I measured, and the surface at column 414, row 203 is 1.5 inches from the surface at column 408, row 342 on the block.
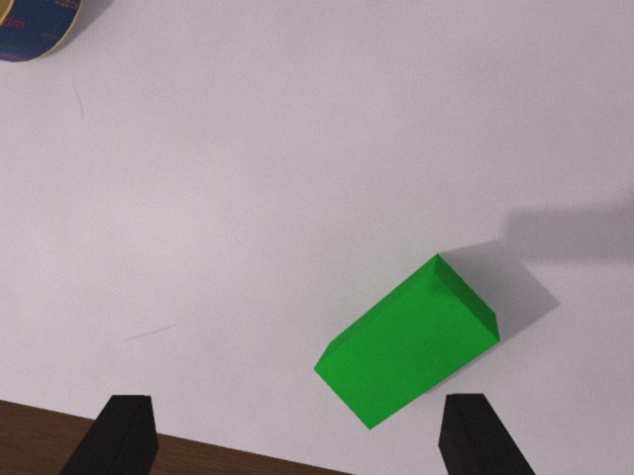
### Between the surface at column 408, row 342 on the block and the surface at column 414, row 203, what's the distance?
1.5 inches

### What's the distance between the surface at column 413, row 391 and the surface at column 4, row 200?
6.5 inches

